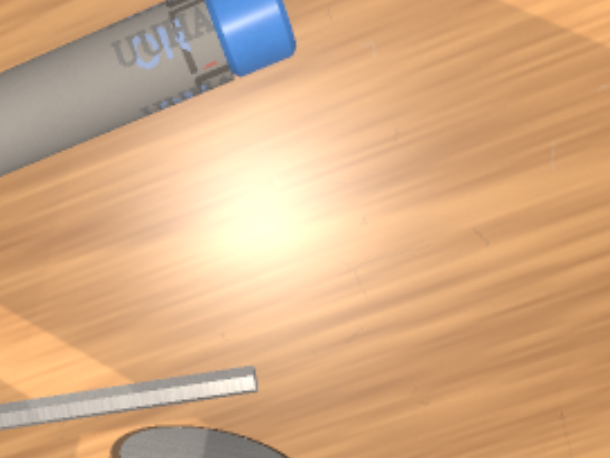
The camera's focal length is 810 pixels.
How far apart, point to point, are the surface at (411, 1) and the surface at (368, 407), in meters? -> 0.069 m
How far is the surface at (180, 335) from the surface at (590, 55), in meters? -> 0.083 m
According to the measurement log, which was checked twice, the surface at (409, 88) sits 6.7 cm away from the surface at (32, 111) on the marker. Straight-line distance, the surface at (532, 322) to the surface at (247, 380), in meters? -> 0.055 m
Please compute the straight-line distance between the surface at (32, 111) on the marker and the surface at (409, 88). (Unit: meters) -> 0.067 m
